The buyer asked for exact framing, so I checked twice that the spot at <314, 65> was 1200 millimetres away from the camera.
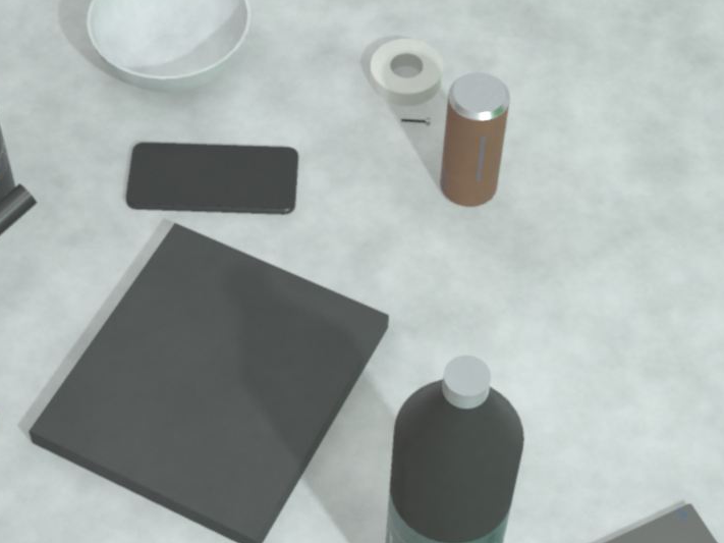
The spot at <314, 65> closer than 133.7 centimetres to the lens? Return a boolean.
True
